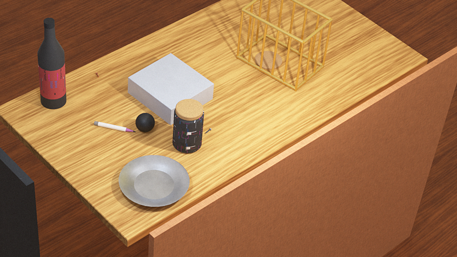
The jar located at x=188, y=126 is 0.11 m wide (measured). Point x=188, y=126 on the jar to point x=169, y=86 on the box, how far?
0.31 m.

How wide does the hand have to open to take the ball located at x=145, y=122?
0.07 m.

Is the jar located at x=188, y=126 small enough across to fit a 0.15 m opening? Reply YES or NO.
YES.

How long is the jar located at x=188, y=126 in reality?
0.21 m.

